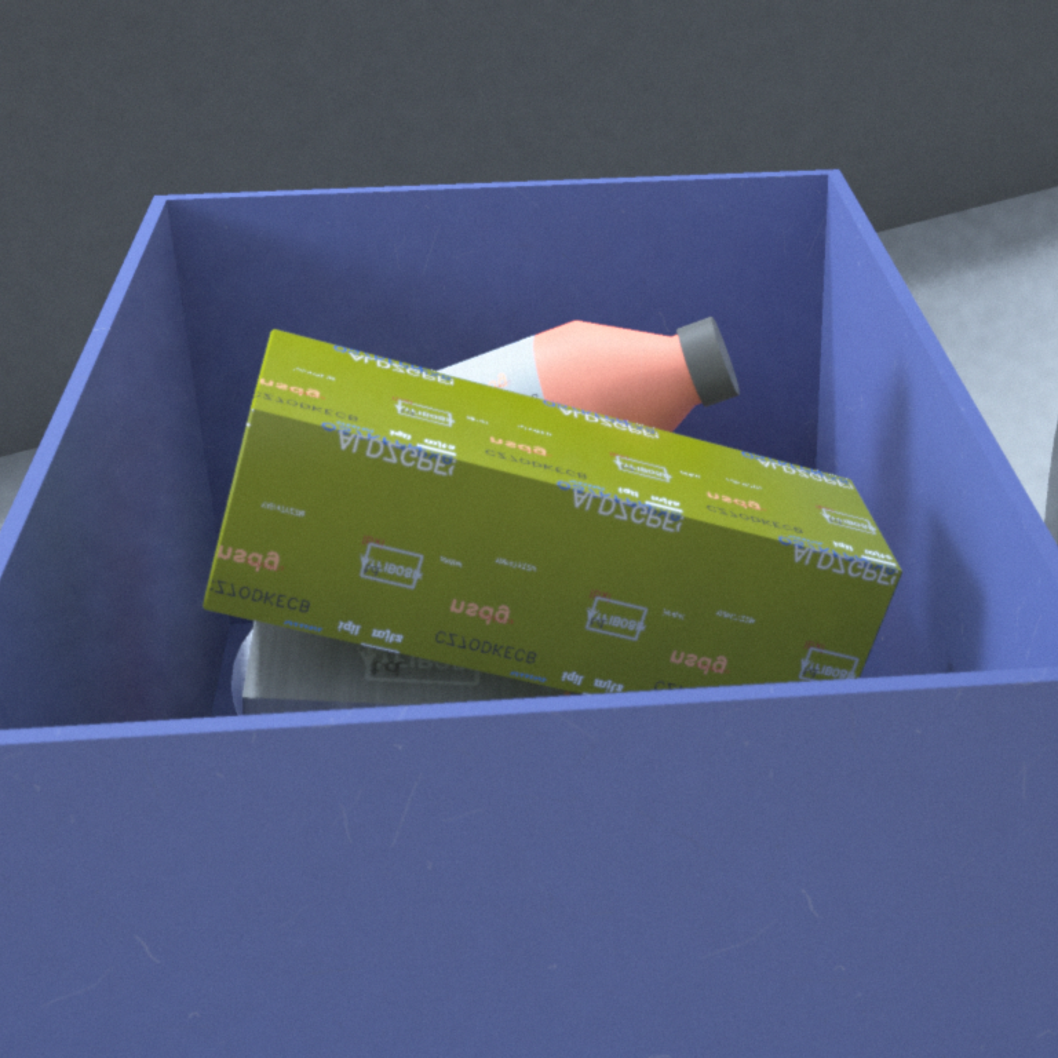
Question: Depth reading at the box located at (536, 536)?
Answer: 52.7 cm

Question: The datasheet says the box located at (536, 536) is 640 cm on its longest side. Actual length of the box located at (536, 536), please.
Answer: 640 cm can't be right. It looks like about 20.2 cm.

